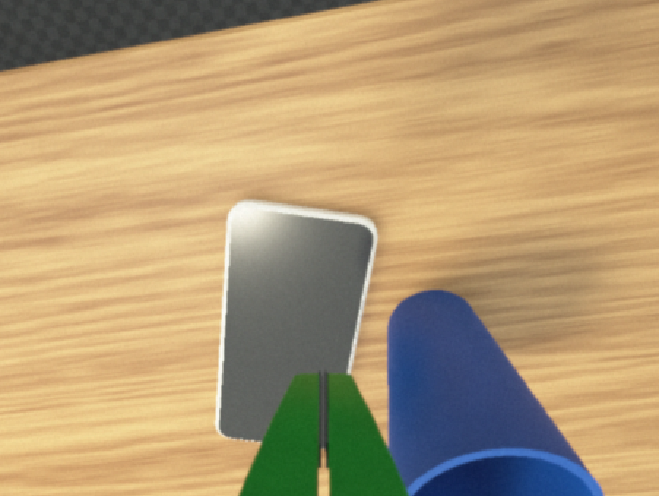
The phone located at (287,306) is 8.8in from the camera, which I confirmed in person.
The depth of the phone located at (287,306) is 8.8in.
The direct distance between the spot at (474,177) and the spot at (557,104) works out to 1.7in.
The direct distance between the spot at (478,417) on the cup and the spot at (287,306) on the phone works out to 4.3in.
